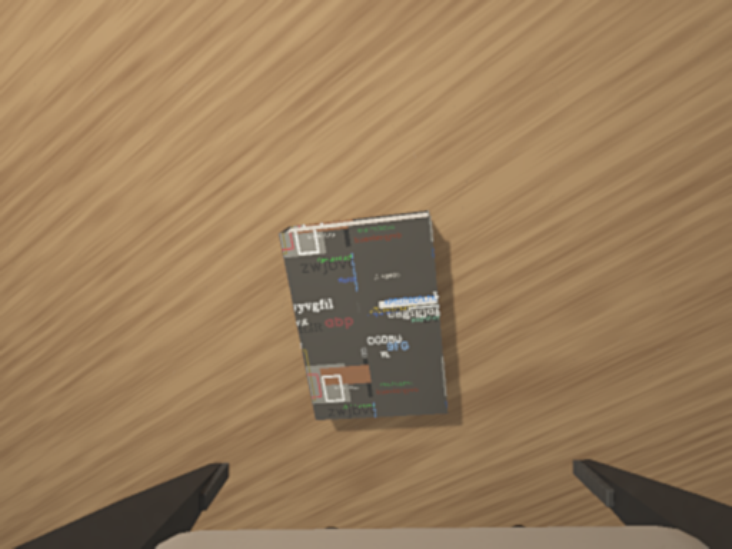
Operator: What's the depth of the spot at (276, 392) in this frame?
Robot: about 39.4 centimeters
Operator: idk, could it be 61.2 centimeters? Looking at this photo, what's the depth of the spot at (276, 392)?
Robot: about 39.4 centimeters
